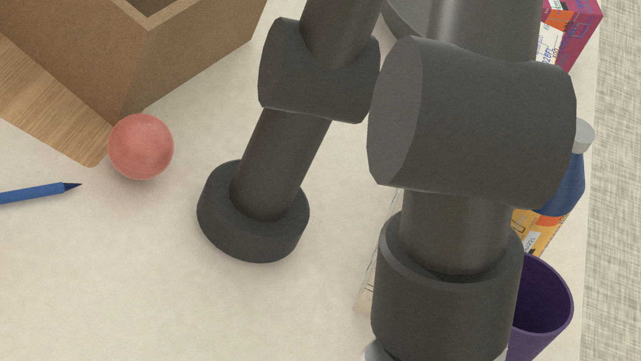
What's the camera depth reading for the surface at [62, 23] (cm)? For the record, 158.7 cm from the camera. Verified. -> 158.7 centimeters
